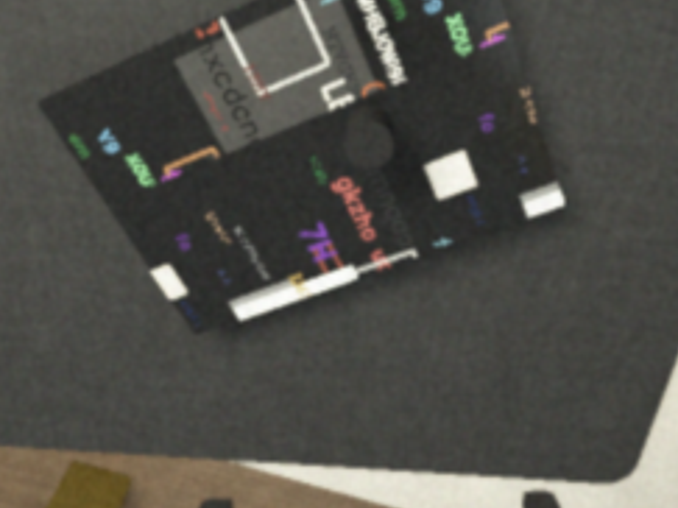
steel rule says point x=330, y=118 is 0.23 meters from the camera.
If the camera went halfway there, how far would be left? It works out to 0.115 meters.
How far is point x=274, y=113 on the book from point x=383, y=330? I get 0.119 meters.
